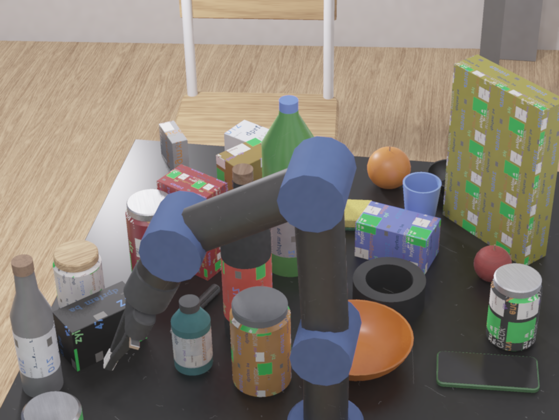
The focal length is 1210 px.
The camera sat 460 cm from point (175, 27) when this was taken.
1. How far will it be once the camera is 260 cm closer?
200 cm
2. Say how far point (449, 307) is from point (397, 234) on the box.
roughly 15 cm
